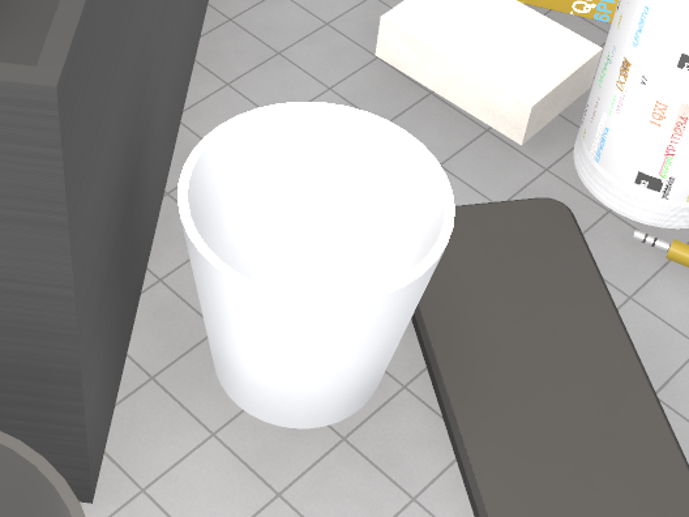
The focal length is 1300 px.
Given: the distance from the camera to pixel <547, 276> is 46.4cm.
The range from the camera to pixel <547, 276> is 46.4cm.
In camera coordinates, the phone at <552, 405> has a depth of 42.8cm.
